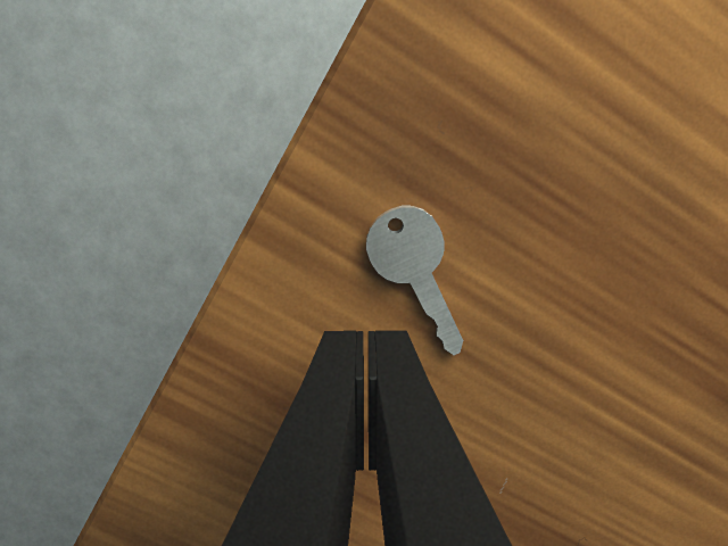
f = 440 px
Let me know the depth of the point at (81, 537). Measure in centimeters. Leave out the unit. 14.5
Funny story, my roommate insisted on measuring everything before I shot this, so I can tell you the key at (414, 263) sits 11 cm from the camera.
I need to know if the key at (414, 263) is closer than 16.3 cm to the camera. yes
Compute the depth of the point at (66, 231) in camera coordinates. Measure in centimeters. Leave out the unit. 101.9
